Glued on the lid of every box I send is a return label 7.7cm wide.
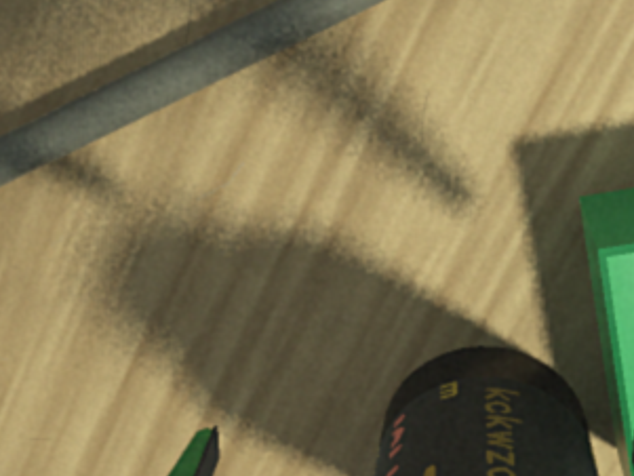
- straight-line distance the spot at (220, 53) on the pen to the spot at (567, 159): 7.4cm
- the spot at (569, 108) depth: 19.7cm
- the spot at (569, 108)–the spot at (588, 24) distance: 1.8cm
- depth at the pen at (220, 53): 19.5cm
